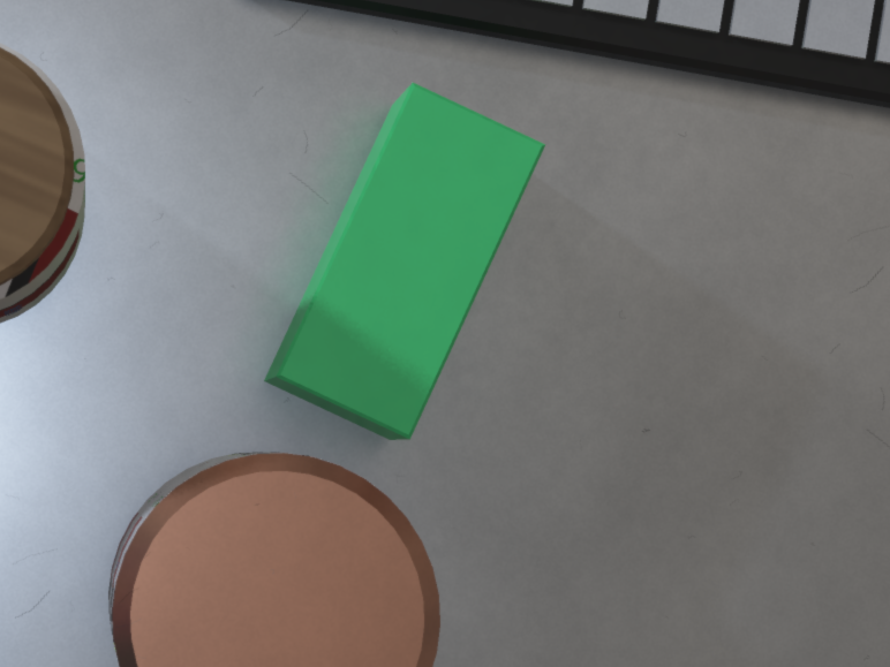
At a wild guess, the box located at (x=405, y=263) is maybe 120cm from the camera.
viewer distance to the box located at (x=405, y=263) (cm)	86.2
